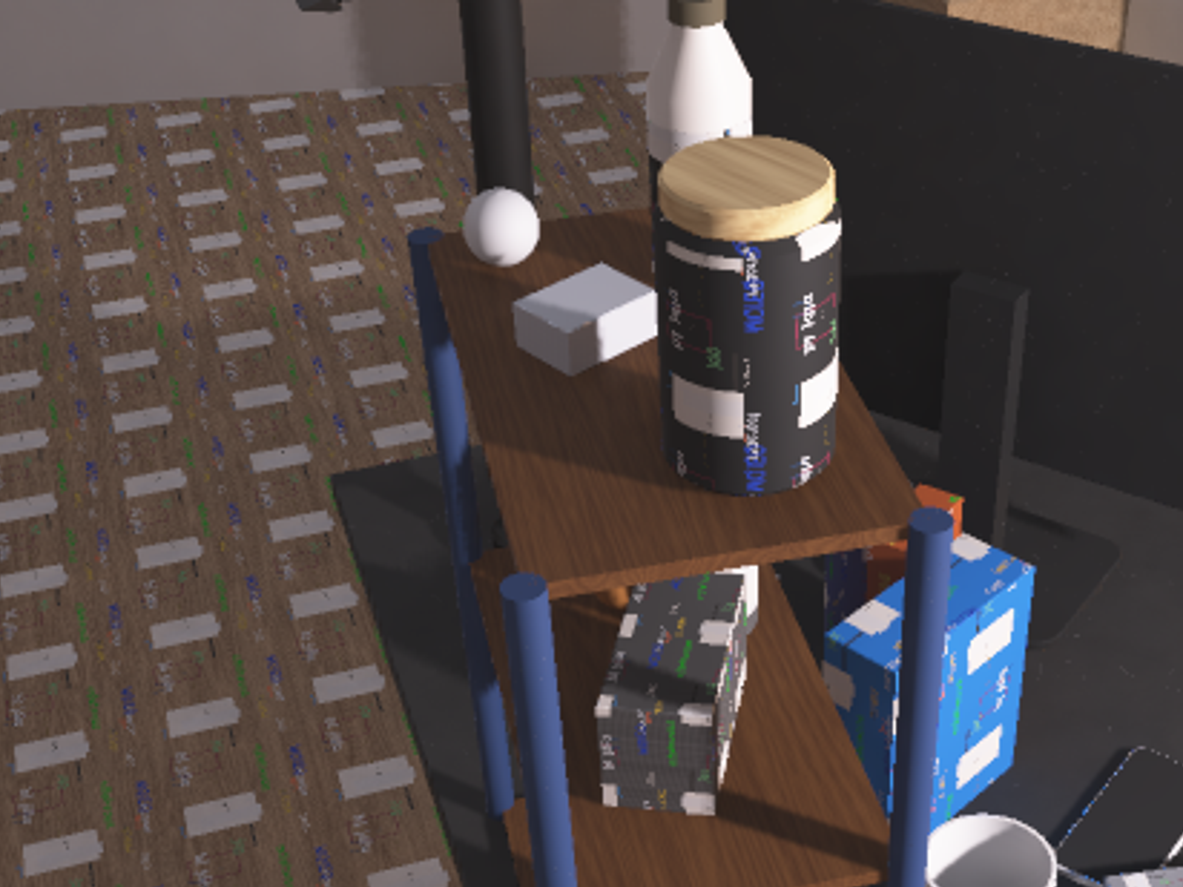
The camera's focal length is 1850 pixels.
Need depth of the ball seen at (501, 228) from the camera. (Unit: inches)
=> Roughly 40.6 inches
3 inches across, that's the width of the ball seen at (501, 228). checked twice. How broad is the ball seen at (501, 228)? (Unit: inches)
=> 3 inches
